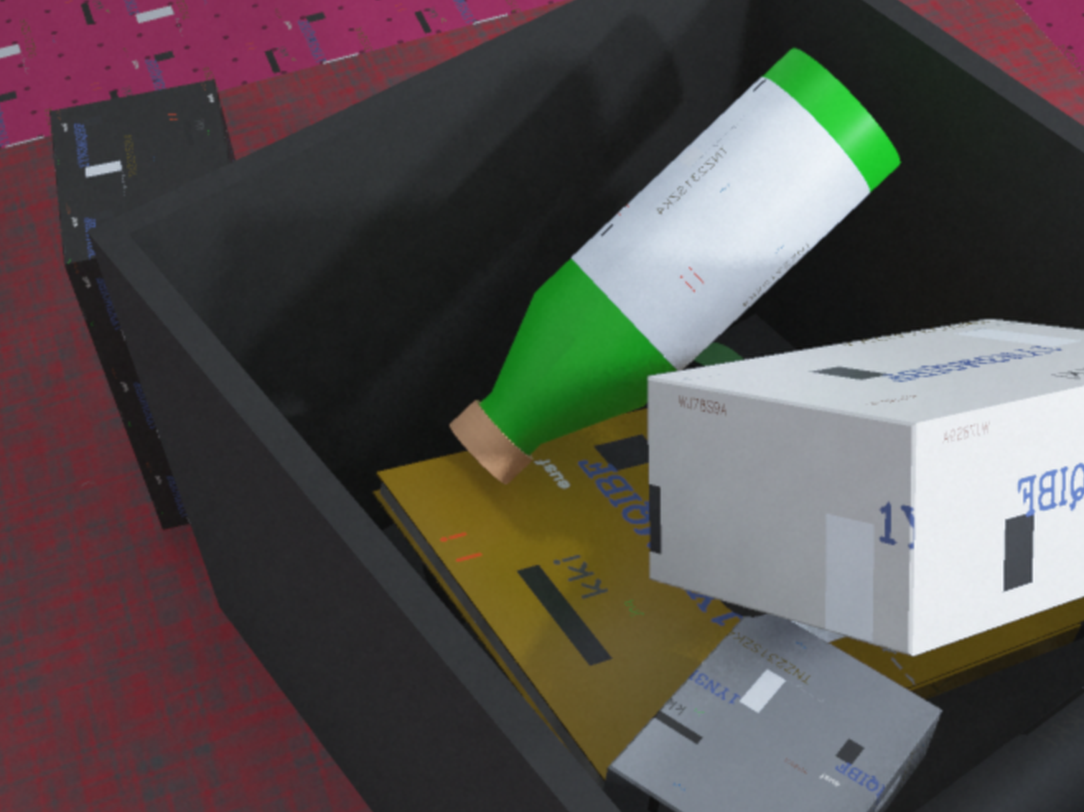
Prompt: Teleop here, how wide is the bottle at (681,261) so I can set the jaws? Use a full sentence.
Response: The width across the bottle at (681,261) works out to 5 cm.

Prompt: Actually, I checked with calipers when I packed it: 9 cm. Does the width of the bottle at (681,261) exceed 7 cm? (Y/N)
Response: Y

